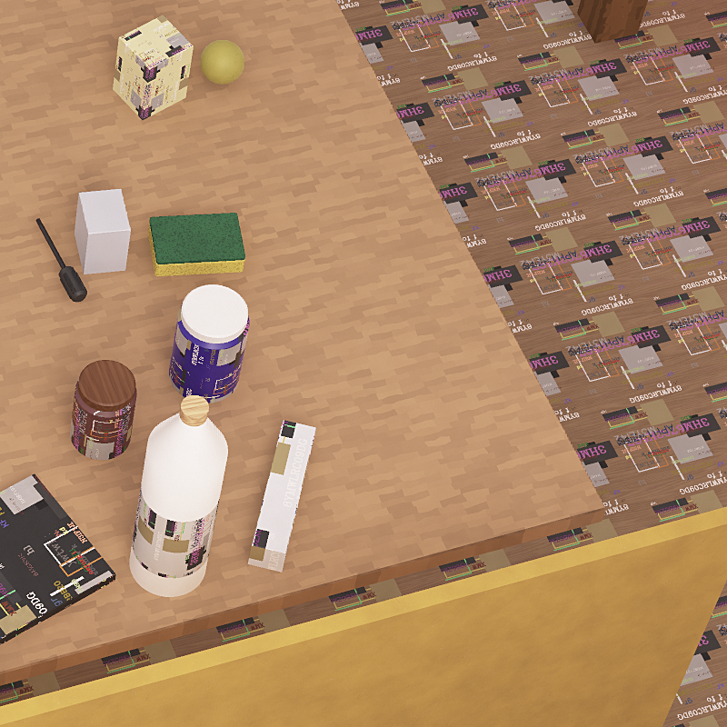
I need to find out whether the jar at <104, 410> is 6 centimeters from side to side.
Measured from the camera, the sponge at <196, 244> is 384 centimeters away.
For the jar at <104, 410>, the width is 7 centimeters.
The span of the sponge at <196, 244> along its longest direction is 11 centimeters.
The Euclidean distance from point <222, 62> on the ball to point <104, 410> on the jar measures 61 centimeters.
